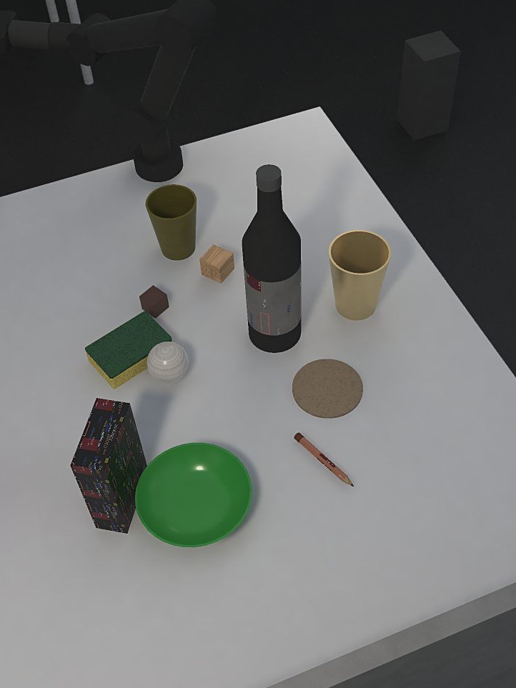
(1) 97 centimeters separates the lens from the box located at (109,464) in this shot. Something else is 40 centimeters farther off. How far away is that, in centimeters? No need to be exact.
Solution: That would be 137 centimeters.
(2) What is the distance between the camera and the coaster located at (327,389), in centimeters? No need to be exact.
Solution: The coaster located at (327,389) has a depth from the camera of 120 centimeters.
